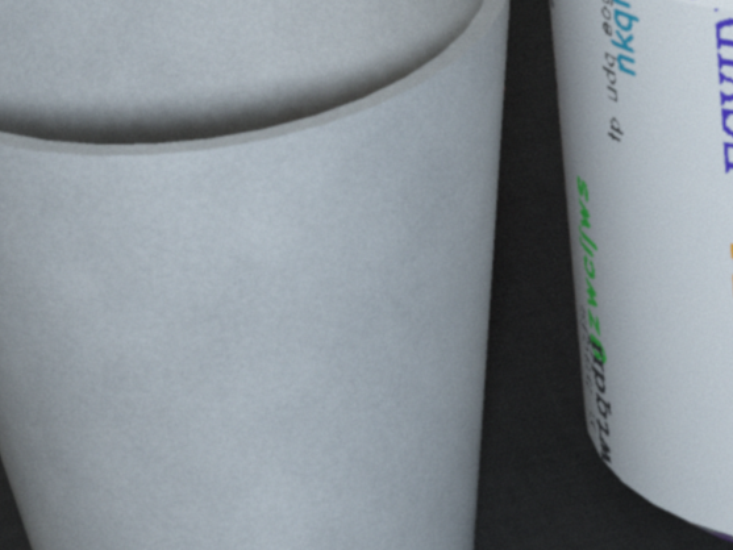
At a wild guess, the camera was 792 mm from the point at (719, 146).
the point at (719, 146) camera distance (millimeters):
637
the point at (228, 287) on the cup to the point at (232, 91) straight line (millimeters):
79
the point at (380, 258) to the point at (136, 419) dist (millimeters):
41
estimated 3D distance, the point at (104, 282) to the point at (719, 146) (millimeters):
89
